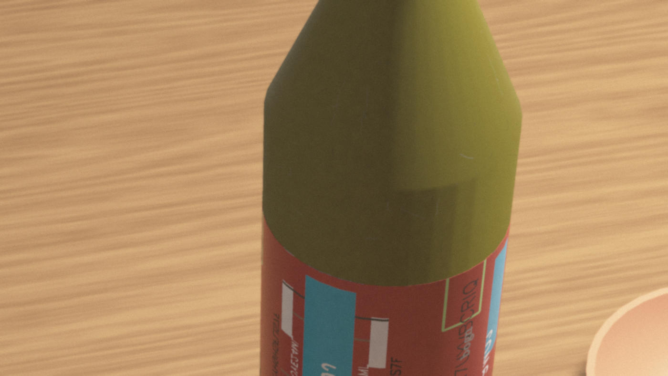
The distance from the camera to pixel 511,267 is 31.5in.
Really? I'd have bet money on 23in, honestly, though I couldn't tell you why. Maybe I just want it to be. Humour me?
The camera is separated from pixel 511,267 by 31.5in.
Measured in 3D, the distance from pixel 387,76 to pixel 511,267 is 11.1in.
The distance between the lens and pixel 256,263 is 31.3in.
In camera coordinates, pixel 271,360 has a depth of 24in.
